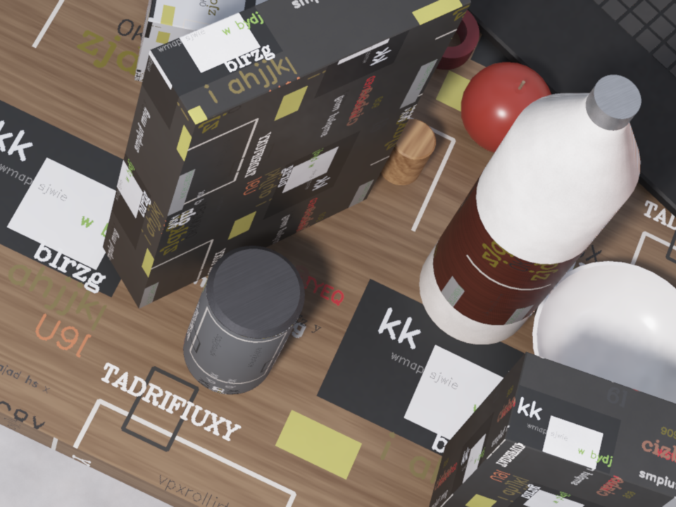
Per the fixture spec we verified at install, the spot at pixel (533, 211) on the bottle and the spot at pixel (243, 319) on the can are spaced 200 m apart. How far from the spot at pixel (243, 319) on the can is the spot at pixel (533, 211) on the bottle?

I think there's been a mix-up: it looks like 202mm, not 200 m.

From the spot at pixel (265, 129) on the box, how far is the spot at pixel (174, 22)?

217mm

